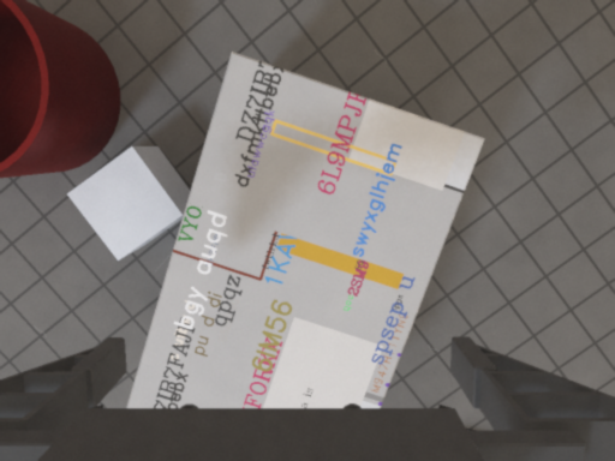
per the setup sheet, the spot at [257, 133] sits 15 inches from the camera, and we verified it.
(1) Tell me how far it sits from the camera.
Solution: 15 inches
